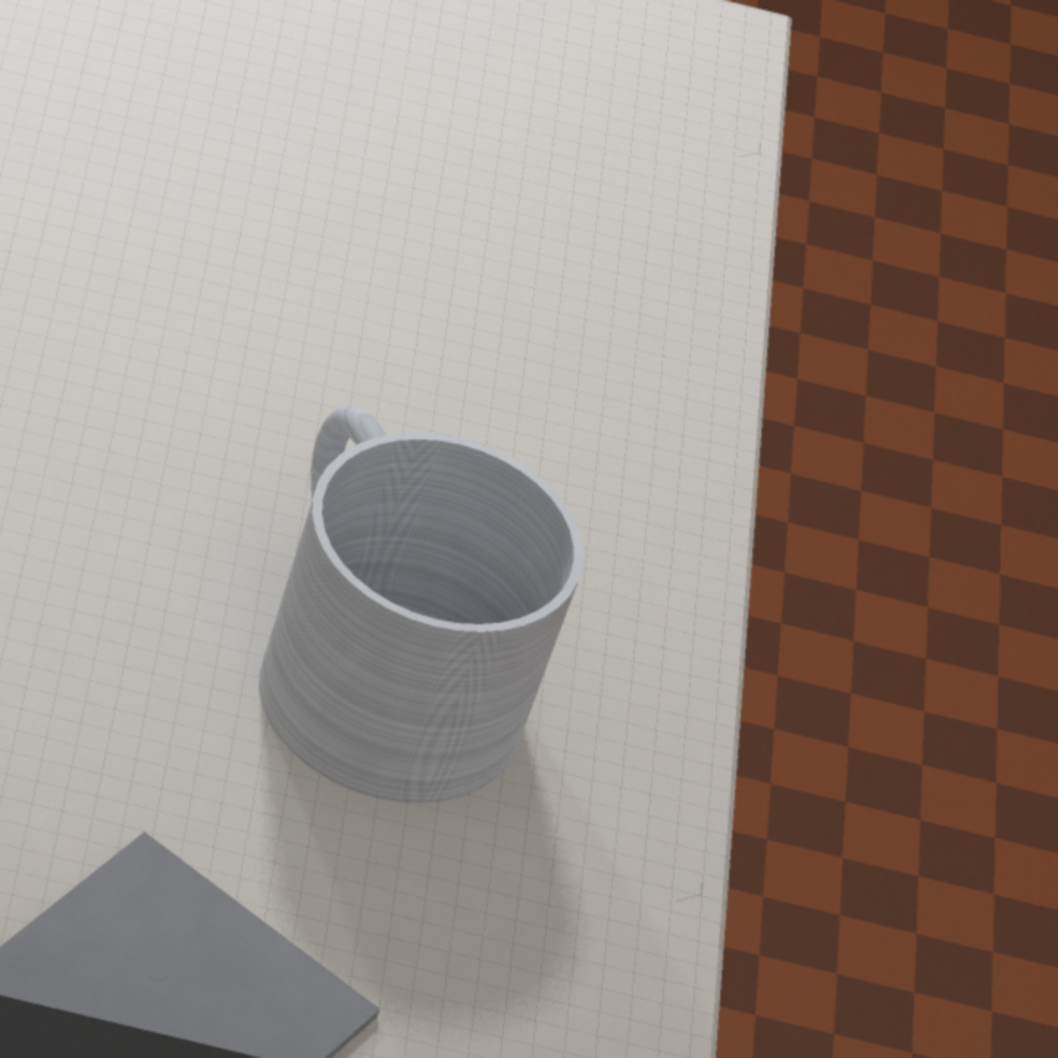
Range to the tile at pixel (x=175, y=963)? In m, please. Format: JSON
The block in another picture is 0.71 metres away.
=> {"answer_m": 1.46}
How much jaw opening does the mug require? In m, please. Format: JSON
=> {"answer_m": 0.08}
